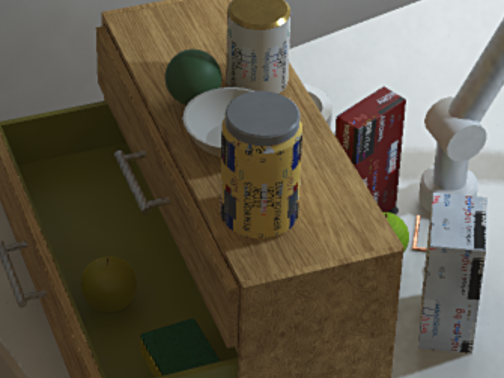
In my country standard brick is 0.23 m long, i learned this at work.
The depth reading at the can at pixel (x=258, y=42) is 2.24 m.
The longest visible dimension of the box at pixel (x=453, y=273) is 0.18 m.
